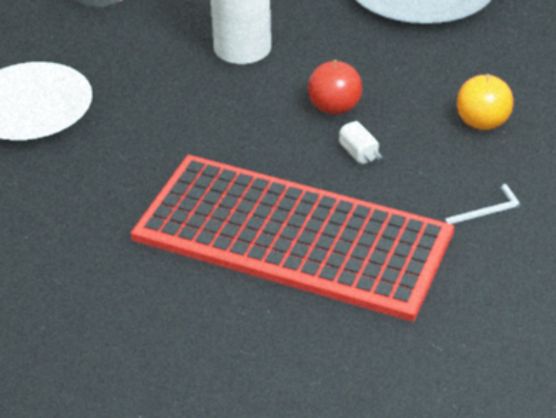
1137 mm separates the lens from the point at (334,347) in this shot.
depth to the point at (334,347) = 1137 mm
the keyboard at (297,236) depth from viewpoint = 1226 mm
